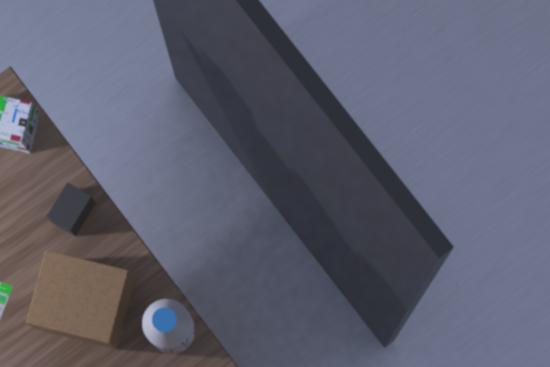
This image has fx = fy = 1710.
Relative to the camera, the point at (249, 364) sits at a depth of 2.87 meters.
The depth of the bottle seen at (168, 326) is 2.08 meters.
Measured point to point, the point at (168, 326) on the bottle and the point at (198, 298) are 0.81 meters apart.
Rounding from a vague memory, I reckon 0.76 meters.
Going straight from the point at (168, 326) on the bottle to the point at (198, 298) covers 0.81 meters.
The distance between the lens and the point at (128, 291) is 2.19 meters.
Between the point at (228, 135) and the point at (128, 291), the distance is 0.66 meters.
